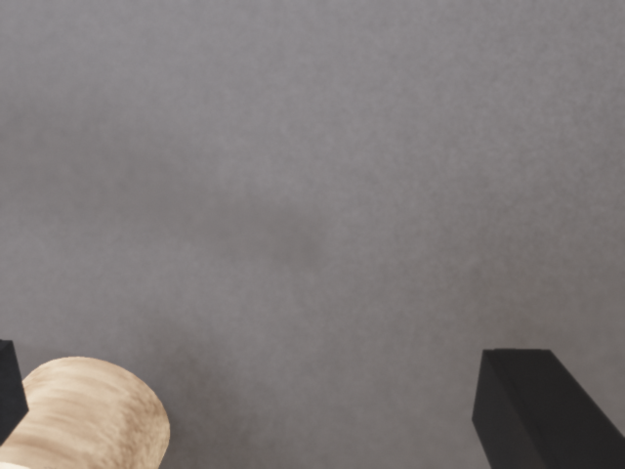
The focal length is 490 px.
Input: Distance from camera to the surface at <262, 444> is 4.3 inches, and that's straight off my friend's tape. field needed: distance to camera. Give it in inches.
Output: 4.3 inches
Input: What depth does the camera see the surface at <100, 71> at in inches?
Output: 3.2 inches
